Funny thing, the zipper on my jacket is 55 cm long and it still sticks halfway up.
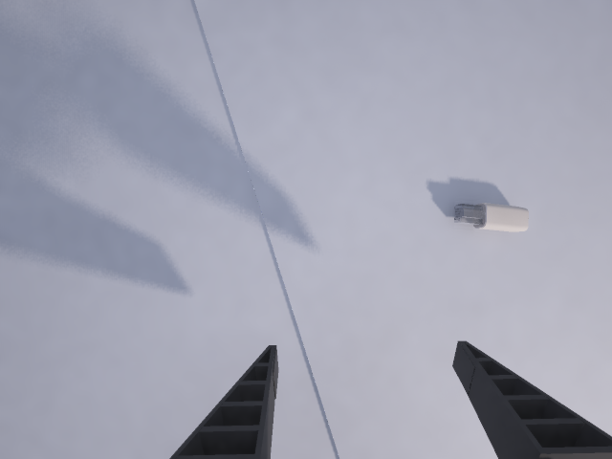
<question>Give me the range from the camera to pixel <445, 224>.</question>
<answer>20 cm</answer>
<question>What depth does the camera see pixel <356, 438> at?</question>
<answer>18 cm</answer>
